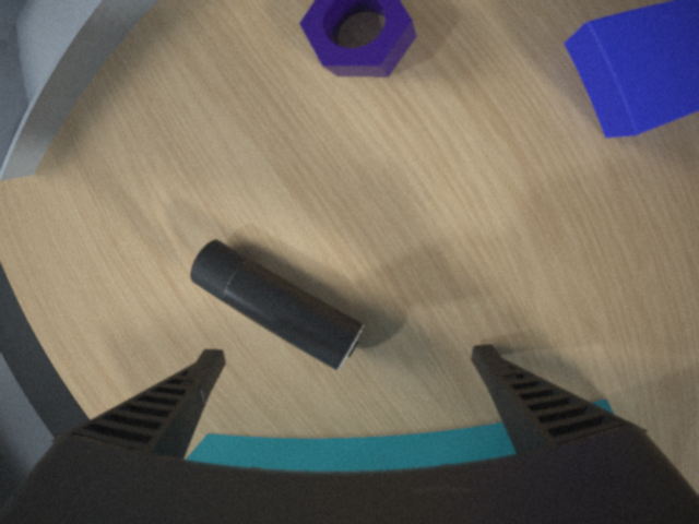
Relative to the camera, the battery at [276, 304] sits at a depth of 13 centimeters.
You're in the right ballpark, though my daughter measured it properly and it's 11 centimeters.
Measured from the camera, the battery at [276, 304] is 11 centimeters away.
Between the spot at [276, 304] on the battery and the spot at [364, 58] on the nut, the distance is 8 centimeters.
